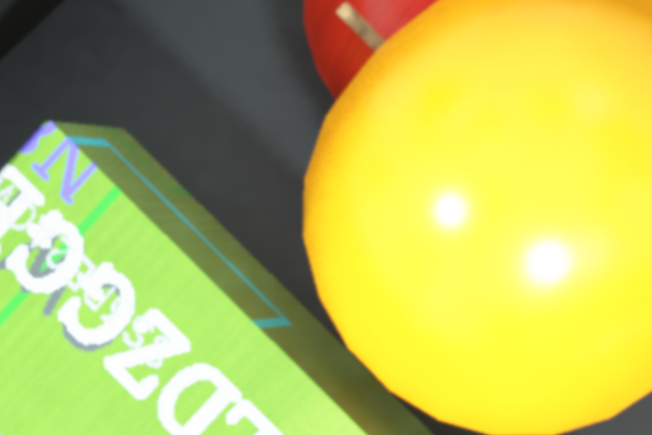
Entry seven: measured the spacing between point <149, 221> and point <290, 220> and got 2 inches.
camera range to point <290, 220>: 19 inches
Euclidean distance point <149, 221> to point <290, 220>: 2 inches
